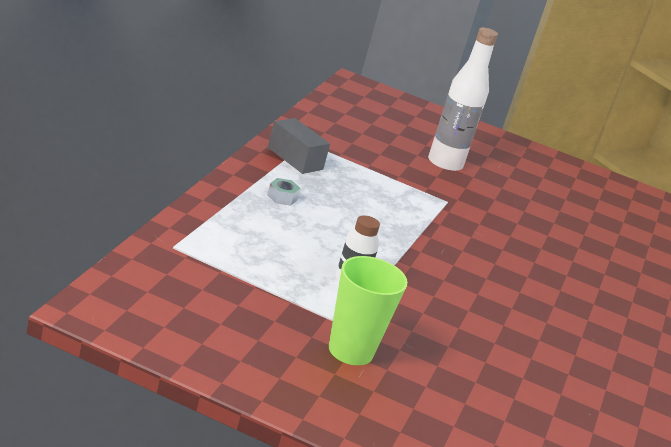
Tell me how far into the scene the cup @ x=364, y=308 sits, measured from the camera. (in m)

About 1.3m

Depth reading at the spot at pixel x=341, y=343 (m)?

About 1.4m

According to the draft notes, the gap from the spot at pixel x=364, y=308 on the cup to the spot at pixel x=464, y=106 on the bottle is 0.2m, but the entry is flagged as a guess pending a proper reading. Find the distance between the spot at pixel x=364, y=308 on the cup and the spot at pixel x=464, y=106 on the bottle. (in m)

About 0.6m

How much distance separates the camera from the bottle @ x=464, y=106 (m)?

About 1.8m

